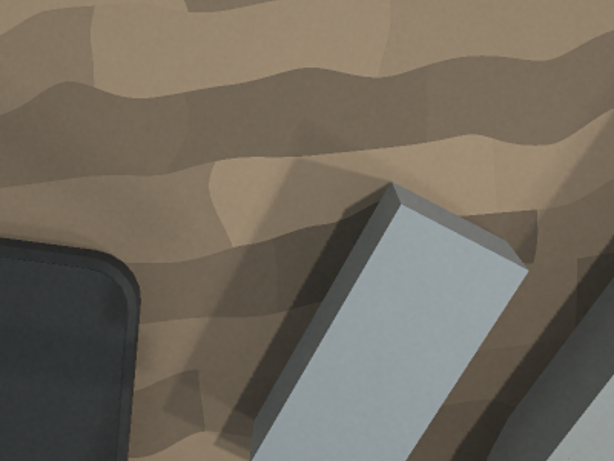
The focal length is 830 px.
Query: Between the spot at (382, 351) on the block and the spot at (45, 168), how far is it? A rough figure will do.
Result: Approximately 8 centimetres.
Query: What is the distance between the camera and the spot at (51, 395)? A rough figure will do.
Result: Approximately 18 centimetres.
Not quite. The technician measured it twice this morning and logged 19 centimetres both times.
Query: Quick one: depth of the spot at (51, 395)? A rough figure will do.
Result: 19 centimetres.
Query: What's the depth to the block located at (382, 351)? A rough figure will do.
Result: Approximately 17 centimetres.
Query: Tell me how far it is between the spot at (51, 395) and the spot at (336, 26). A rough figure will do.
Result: Approximately 11 centimetres.
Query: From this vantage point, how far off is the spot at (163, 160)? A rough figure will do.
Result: Approximately 18 centimetres.
